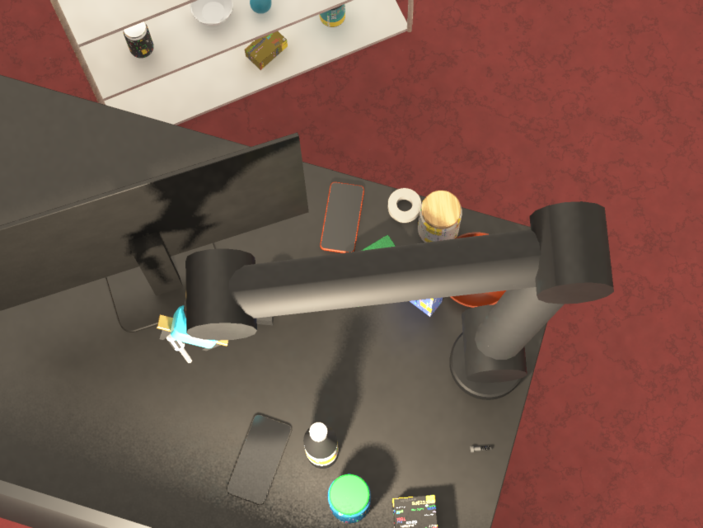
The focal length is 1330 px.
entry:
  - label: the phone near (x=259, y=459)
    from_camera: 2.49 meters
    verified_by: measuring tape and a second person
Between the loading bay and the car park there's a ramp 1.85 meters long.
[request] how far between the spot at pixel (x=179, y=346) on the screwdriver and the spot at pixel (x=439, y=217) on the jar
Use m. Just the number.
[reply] 0.56
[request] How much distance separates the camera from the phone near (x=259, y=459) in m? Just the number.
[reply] 2.49
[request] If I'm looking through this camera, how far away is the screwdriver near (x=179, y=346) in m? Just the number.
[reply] 2.28
